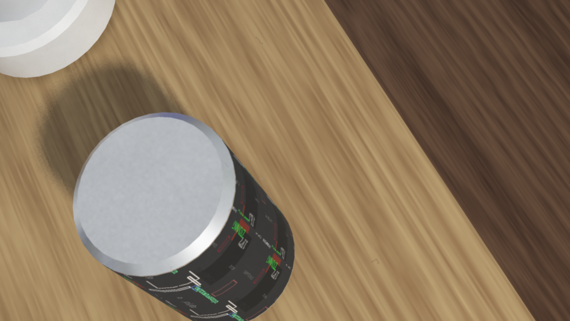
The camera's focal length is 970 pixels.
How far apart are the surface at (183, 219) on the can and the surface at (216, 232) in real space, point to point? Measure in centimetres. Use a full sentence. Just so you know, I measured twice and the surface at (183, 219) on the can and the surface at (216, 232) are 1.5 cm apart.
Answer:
From the surface at (183, 219) on the can to the surface at (216, 232) it is 1.5 cm.
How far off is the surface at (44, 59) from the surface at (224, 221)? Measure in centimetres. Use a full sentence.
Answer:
Measured point to point, the surface at (224, 221) and the surface at (44, 59) are 21.9 cm apart.
